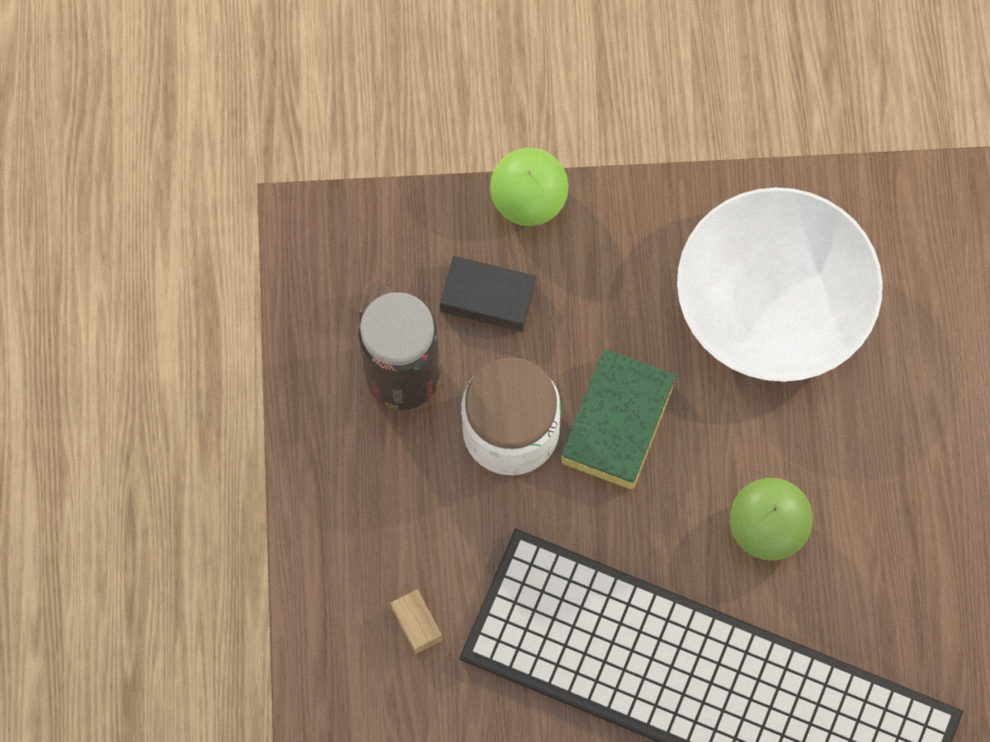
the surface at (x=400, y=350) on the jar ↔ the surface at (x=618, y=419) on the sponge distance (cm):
23
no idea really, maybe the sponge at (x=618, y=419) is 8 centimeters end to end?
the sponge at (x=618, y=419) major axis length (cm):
11
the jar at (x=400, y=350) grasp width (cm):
7
